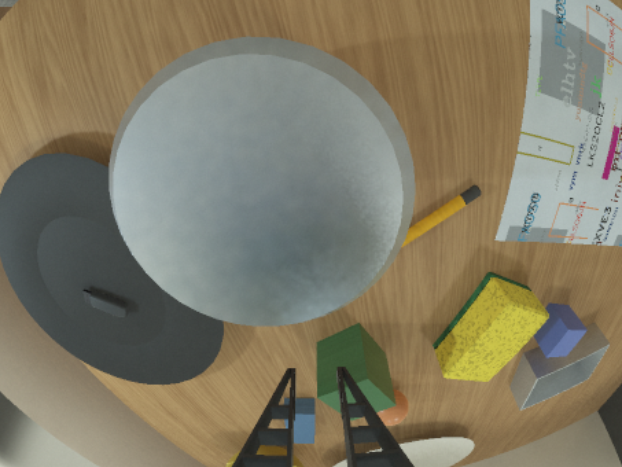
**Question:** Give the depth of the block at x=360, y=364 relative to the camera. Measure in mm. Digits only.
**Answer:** 193

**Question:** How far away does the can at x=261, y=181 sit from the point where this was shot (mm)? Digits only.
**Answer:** 59

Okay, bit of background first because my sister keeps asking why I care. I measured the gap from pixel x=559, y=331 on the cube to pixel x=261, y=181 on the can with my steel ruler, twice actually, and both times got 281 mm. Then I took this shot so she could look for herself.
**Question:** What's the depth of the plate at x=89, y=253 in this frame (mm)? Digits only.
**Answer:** 181

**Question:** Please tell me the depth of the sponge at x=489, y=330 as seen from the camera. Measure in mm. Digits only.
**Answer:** 174

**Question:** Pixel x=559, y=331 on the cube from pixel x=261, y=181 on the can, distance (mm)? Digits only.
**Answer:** 281

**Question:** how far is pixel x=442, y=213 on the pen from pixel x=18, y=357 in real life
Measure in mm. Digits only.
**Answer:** 2715

